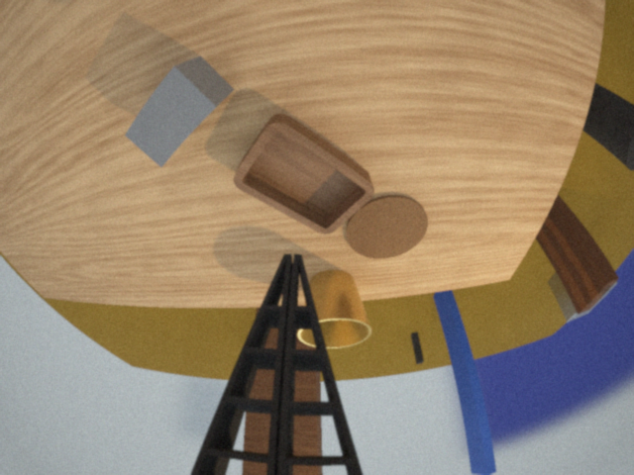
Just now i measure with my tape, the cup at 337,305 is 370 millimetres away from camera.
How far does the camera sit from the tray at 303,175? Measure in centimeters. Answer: about 30.2cm
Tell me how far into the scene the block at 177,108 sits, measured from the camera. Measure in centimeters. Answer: about 18.4cm
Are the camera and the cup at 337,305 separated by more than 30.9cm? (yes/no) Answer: yes
